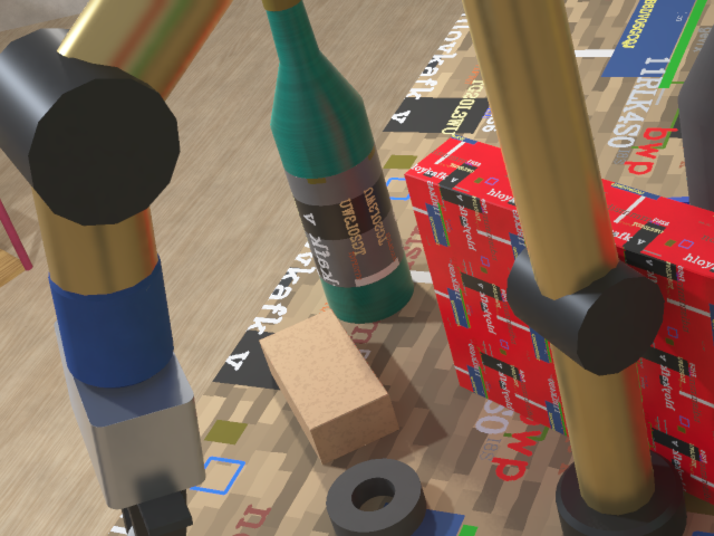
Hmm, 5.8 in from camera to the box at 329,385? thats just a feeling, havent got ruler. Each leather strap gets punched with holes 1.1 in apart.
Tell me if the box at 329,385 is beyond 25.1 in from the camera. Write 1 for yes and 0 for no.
1
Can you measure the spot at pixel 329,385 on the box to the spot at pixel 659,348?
Around 11.2 in.
